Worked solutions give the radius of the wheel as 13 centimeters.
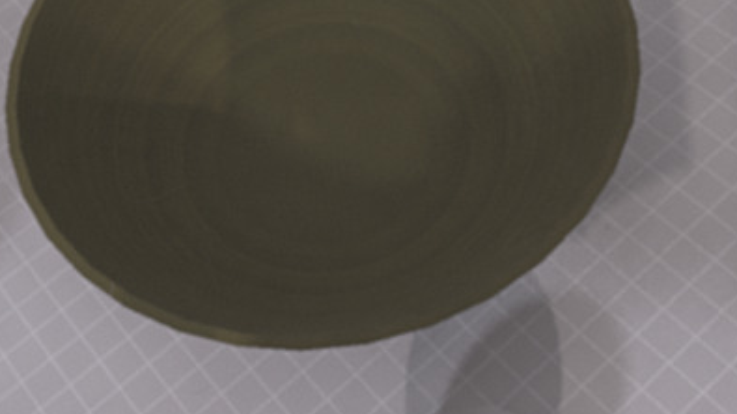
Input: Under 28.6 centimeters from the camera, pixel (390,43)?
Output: Yes.
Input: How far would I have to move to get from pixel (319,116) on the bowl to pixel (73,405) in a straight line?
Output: About 11.4 centimeters apart.
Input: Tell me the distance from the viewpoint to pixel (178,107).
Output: The camera is 23.1 centimeters from pixel (178,107).
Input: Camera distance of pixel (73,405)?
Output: It's 19.9 centimeters away.
